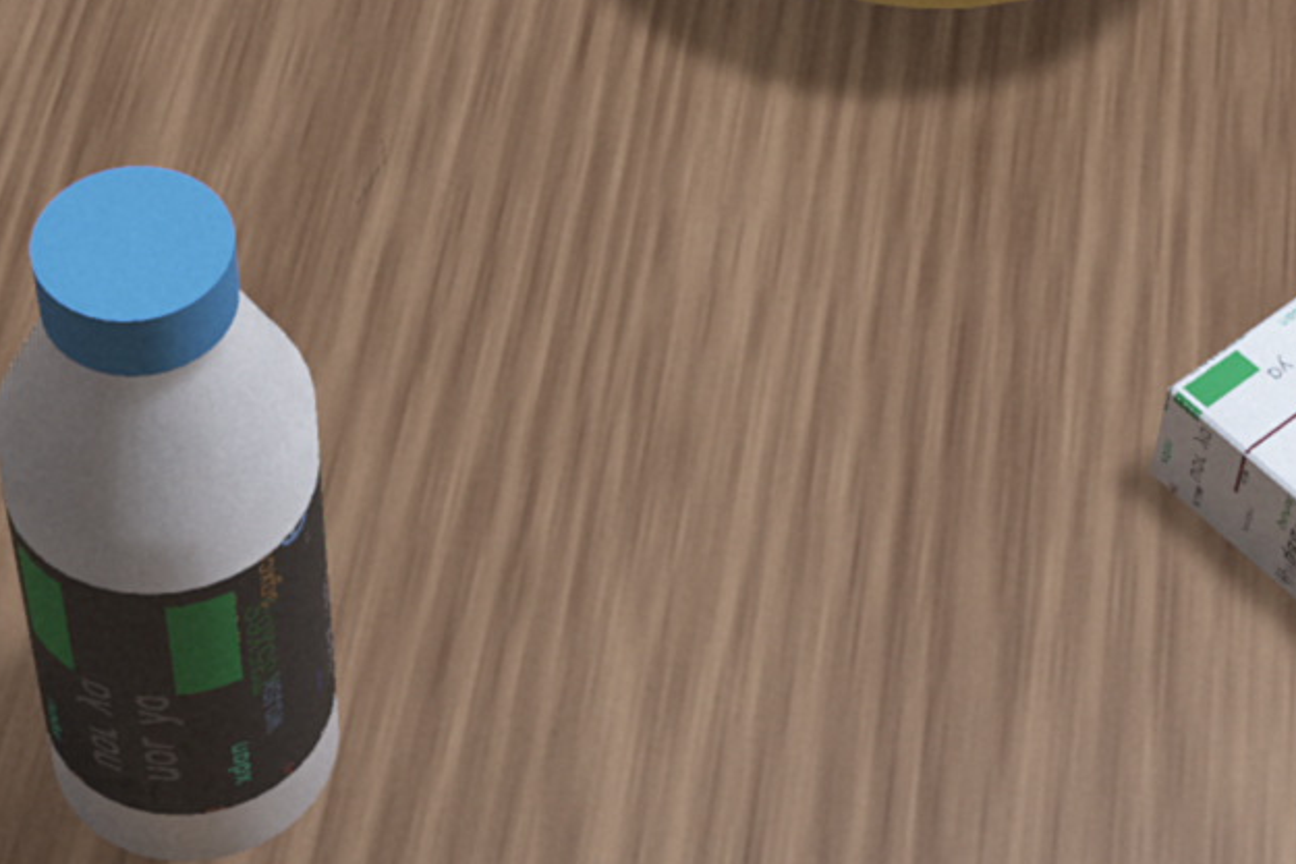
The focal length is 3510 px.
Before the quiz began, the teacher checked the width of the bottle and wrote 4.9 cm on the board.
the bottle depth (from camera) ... 53.2 cm
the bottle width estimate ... 4.9 cm
